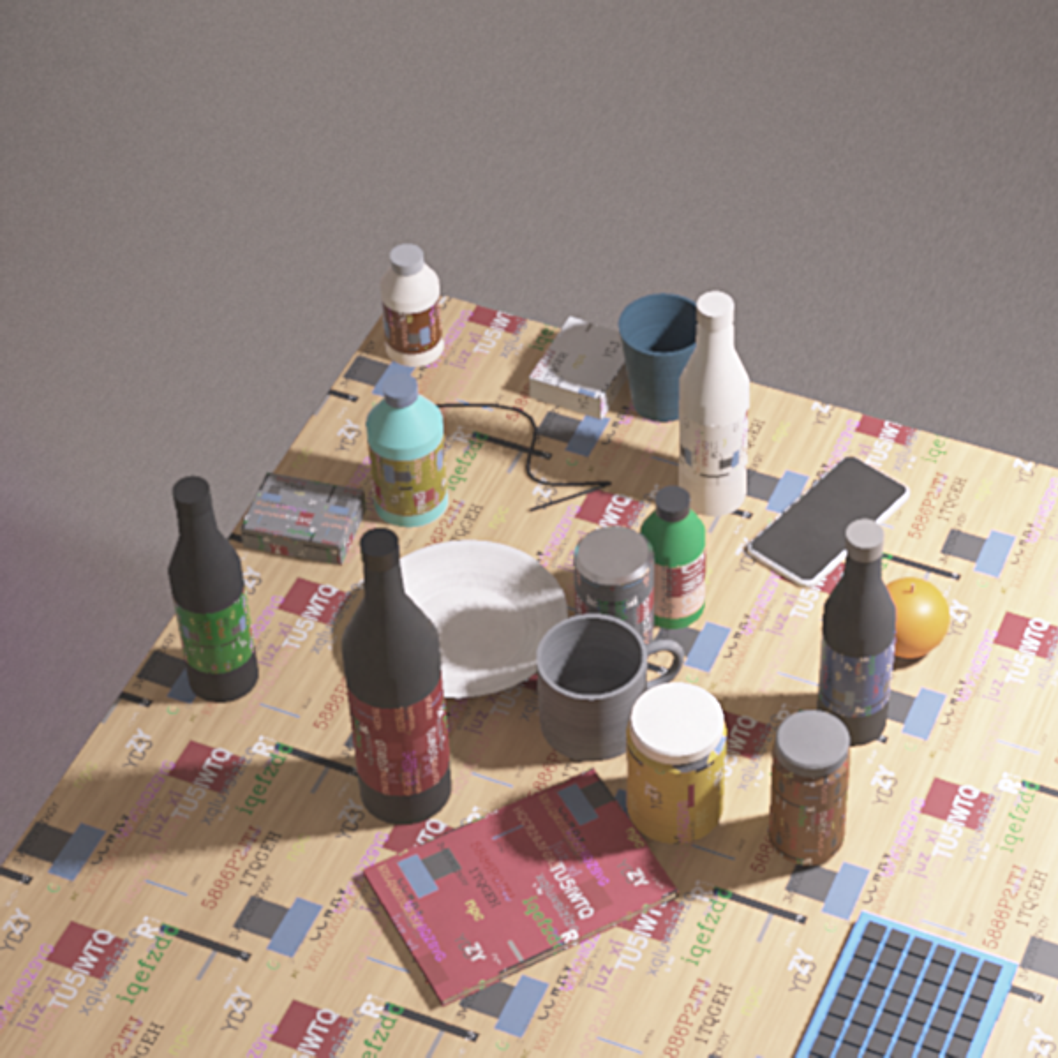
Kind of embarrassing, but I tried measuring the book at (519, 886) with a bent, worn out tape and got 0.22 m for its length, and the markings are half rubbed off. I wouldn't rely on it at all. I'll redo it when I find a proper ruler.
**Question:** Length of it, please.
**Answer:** 0.21 m.

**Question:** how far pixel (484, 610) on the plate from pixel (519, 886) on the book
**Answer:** 0.3 m.

